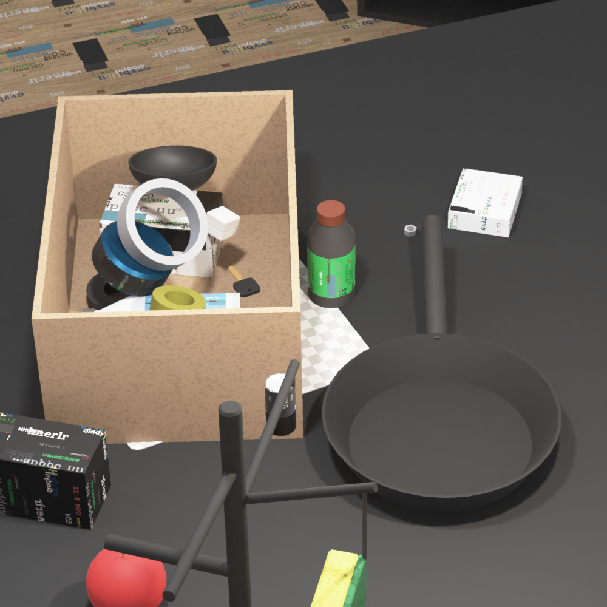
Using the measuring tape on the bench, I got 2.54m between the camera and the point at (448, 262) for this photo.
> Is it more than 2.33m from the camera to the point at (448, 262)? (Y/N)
Y
